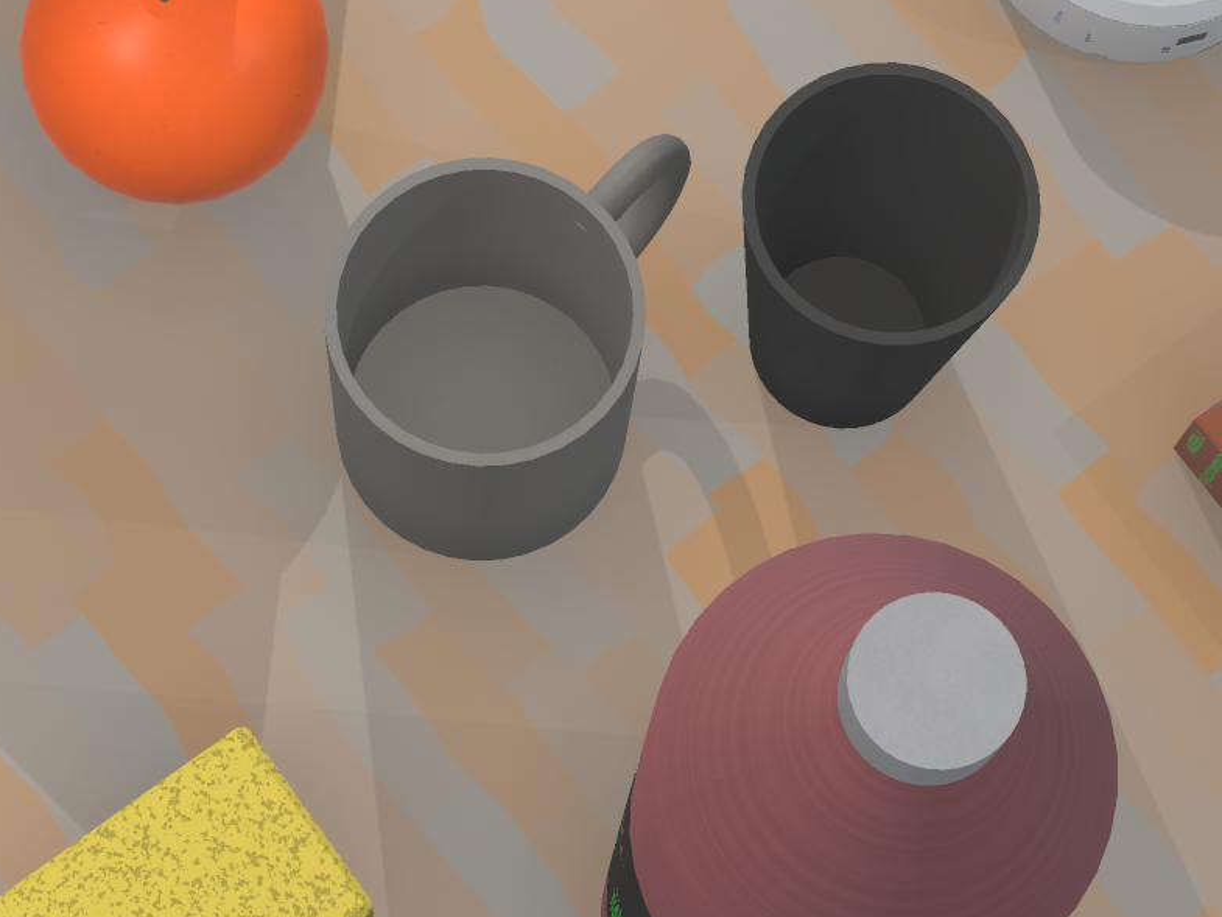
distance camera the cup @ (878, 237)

93.7 cm

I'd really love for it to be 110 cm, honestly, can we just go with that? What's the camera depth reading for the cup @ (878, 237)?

93.7 cm

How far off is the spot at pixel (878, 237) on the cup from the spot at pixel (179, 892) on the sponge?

24.4 cm

